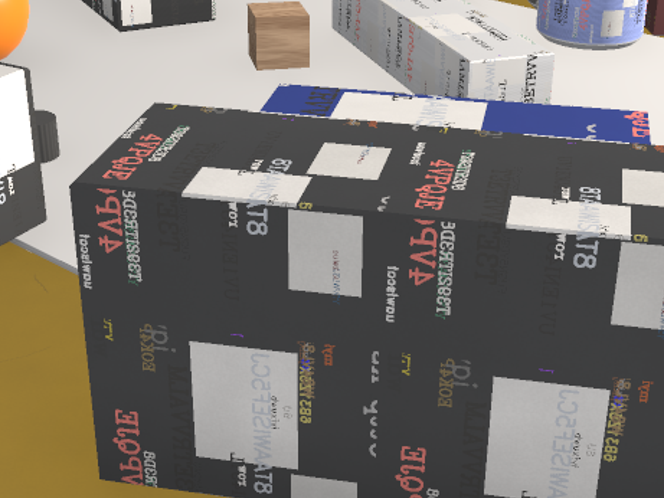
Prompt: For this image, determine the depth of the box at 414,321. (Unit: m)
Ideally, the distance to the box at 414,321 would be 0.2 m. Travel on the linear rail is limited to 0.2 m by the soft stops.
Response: 0.303 m

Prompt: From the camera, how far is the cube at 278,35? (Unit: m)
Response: 0.673 m

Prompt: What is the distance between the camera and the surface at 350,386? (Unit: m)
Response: 0.316 m

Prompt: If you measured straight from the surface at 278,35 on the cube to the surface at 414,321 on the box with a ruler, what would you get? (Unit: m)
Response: 0.398 m

